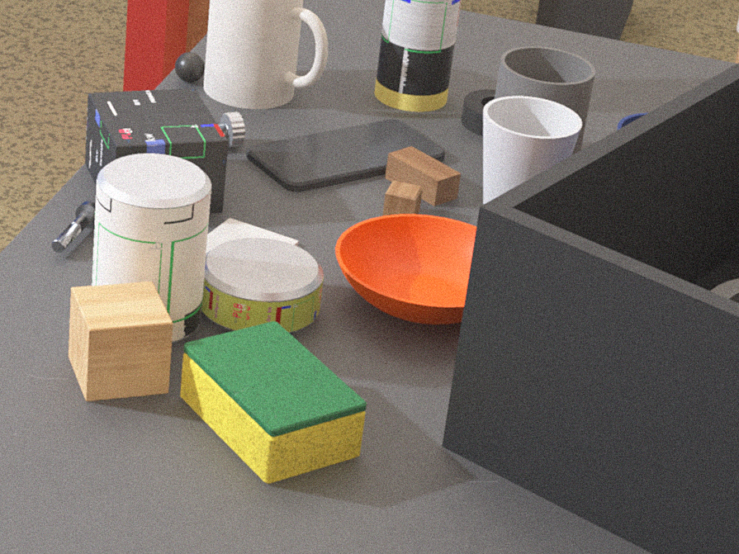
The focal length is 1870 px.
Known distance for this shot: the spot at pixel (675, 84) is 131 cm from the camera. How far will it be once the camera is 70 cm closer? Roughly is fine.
61 cm
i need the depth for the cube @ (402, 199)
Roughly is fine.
107 cm
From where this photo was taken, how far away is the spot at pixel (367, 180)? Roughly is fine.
112 cm
